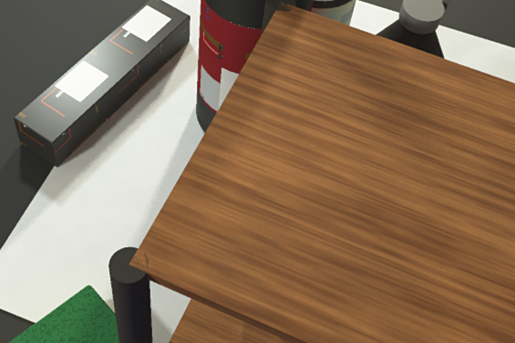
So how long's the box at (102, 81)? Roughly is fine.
19 cm
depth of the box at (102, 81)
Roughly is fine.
69 cm
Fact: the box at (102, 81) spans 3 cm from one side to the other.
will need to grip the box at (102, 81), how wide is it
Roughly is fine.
3 cm
